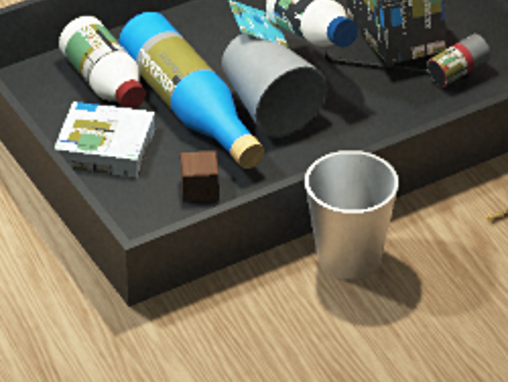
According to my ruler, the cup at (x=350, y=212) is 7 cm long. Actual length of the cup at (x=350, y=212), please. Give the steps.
Physical size = 7.0 cm (as stated)
No estimate is needed, so the answer is 7.0 cm.
